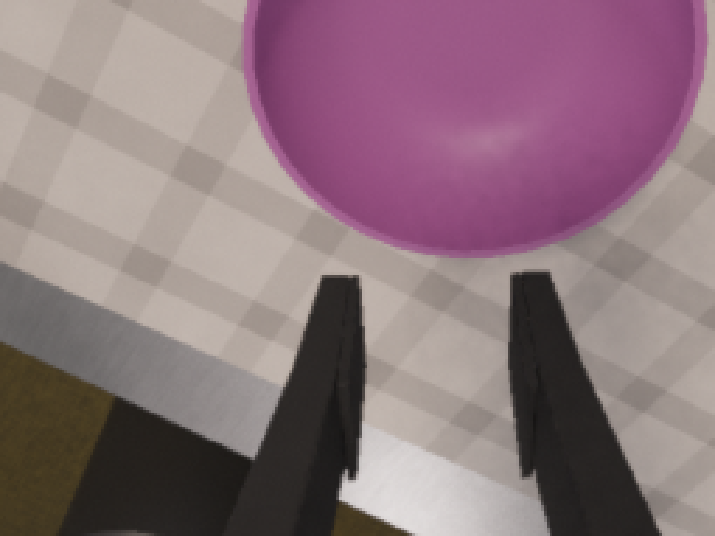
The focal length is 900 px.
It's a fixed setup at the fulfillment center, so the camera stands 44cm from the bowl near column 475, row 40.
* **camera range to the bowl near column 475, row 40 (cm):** 44
